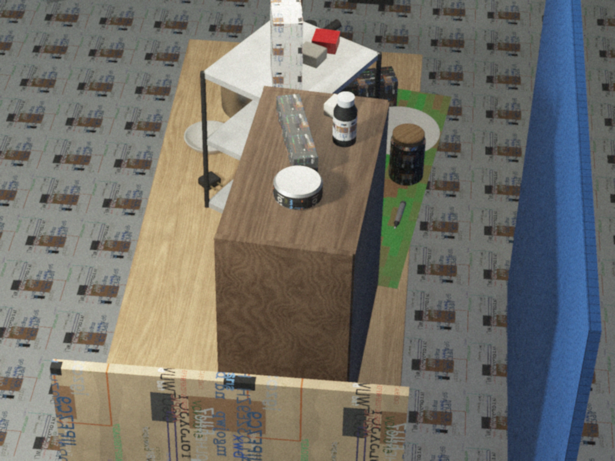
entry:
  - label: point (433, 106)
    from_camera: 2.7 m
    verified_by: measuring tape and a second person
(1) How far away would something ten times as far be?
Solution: 27 m
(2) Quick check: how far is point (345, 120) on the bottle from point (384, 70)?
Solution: 0.63 m
